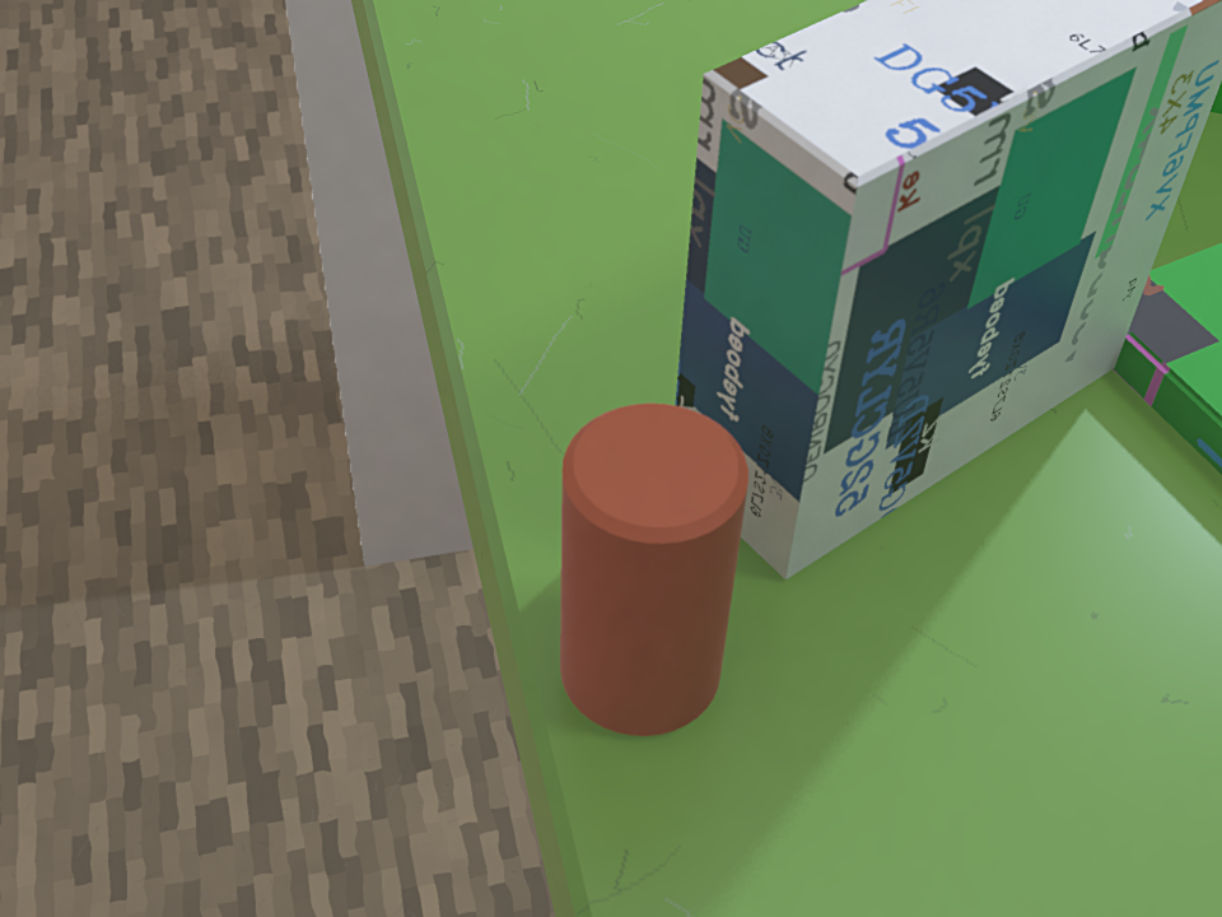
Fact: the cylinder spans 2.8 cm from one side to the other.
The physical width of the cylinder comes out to 2.8 cm.
